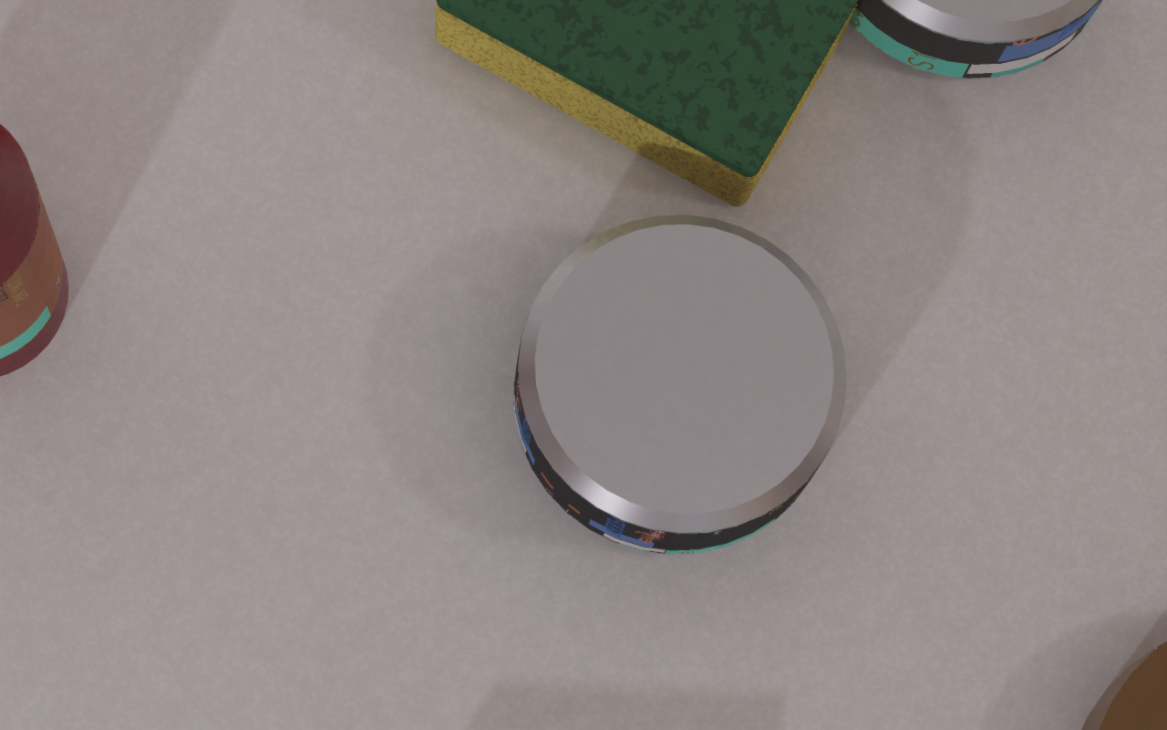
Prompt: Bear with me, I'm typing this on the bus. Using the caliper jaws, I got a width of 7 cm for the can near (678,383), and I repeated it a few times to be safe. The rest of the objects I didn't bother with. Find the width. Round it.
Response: 7 cm wide.

